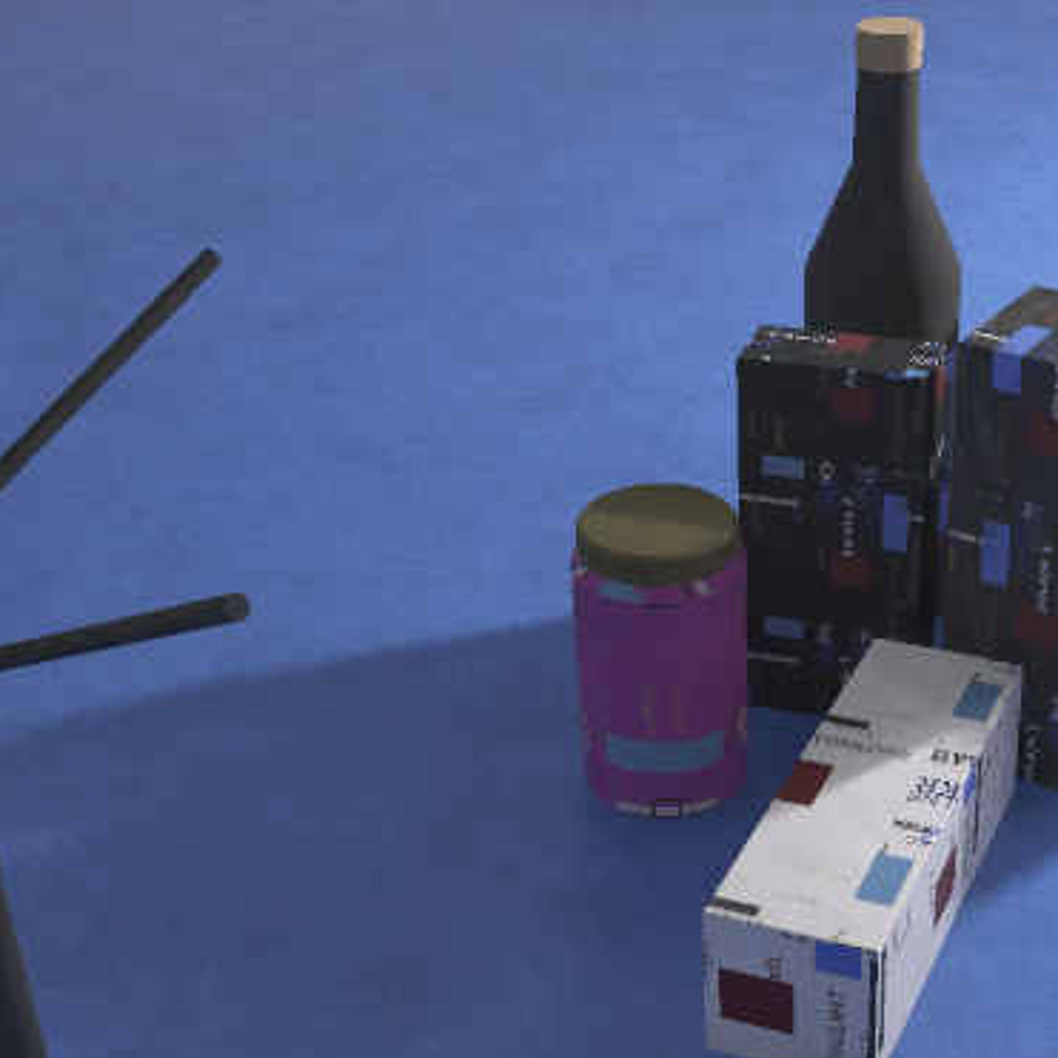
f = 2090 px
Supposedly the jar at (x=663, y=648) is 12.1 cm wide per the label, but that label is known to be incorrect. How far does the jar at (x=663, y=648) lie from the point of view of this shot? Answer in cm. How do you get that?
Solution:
Actual size ≈ 7.3 cm
Endpoints: (578, 651), (746, 648)
Size in pixels = √((746 − 578)² + (651 − 648)²) = 168 px
Depth = focal length × actual size / size in pixels = 2090 × 7.3 / 168 = 90.8 cm
